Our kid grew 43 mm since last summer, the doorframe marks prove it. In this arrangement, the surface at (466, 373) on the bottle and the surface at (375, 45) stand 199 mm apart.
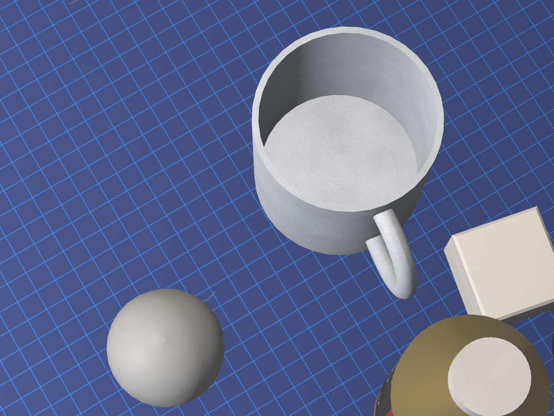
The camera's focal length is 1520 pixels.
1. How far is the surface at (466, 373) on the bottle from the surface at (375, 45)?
199 mm
